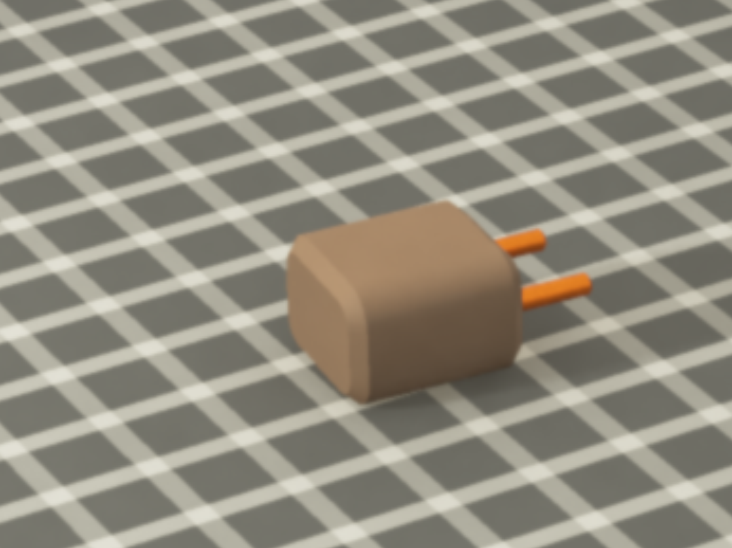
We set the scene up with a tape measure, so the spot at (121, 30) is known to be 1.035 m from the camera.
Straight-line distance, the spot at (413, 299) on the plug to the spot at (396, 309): 0.004 m.
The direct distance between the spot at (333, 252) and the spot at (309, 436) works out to 0.035 m.
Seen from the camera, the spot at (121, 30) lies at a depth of 1.035 m.
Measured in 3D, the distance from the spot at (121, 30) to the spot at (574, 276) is 0.164 m.
